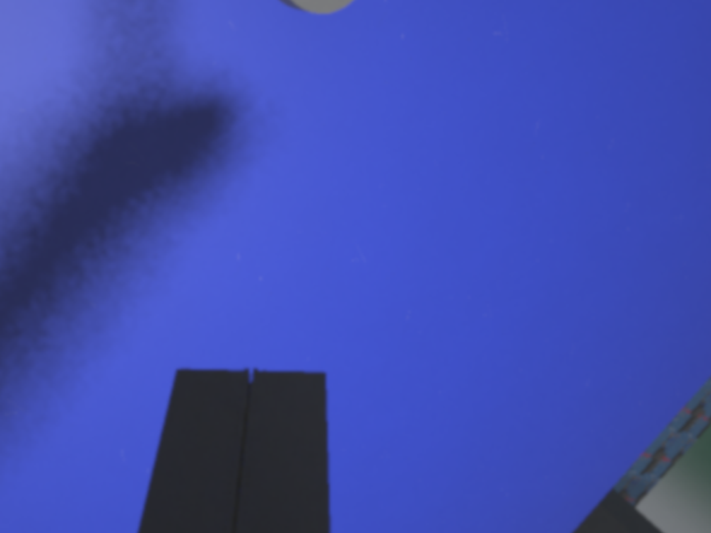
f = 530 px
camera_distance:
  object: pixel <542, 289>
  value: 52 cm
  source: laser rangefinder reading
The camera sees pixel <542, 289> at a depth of 52 cm.
